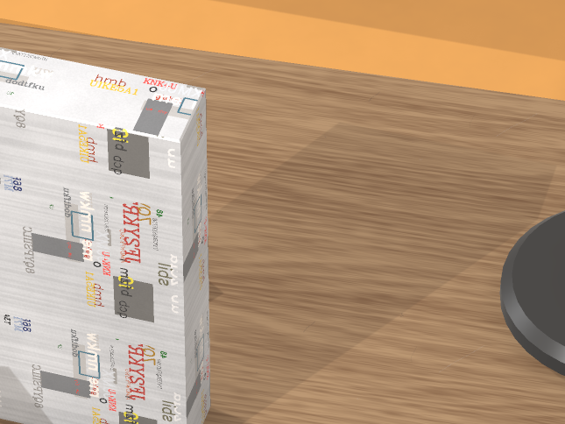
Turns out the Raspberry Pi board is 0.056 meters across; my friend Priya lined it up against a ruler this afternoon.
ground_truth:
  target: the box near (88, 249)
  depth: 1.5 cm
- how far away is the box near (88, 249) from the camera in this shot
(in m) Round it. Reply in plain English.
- It looks closer to 1.5 meters, so I'd double-check that 1.5 cm.
